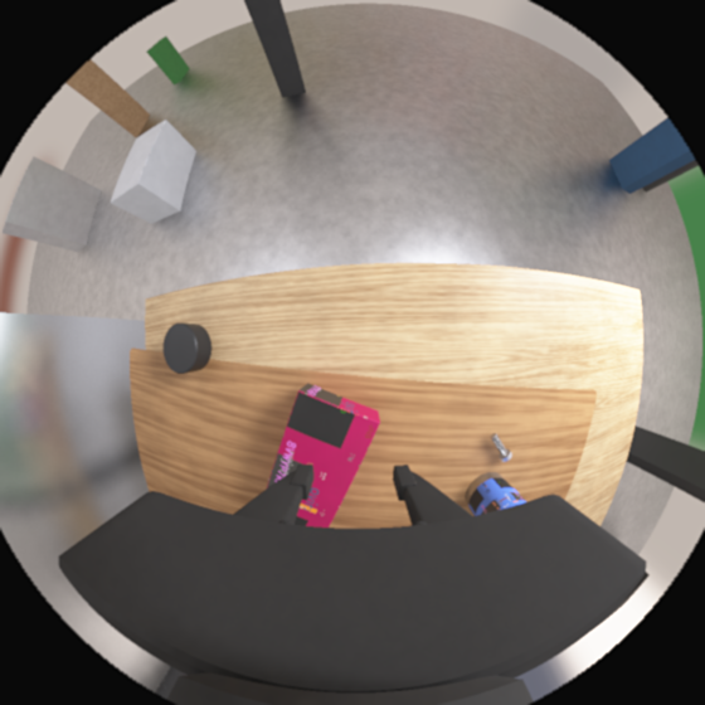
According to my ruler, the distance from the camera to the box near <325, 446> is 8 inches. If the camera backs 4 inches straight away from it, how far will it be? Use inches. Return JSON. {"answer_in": 12}
